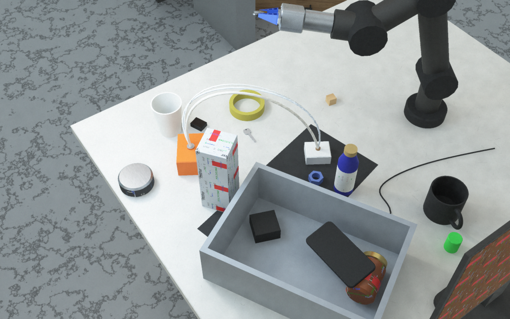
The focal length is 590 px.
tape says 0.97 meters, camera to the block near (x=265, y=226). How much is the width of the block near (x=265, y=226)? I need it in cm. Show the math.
Distance from the camera = 97.0 cm (given)
Opposite edges: (251, 229), (278, 223)
Apparent size = √((278 - 251)² + (229 - 223)²) = 28 px
Actual size = distance from the camera × apparent size / focal length = 97.0 × 28 / 590 = 4.6 cm
